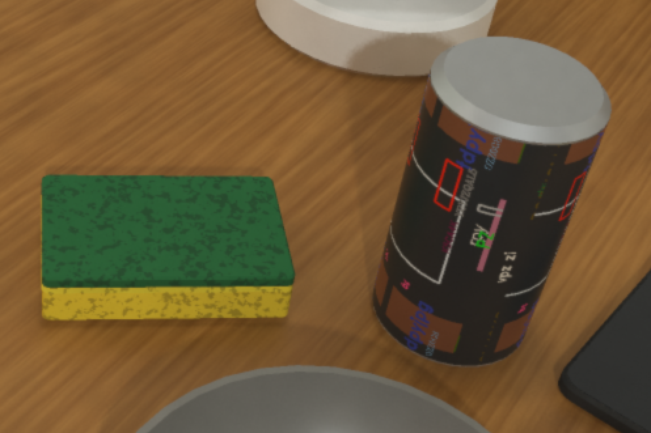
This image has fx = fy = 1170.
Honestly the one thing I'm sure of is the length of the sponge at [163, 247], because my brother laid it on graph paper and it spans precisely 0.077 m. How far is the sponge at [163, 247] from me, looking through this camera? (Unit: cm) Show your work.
Physical size = 7.7 cm (your figure)
Edges: (42, 247), (288, 247)
Apparent size = 288 - 42 = 246 px
Distance from the camera = focal length · physical size / apparent size = 1170 · 7.7 / 246 = 36.6 cm
